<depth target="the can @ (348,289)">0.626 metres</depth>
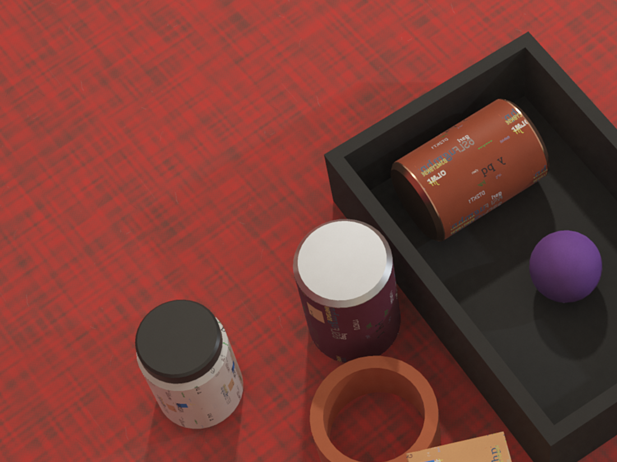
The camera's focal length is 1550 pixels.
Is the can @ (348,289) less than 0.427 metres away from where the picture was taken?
no

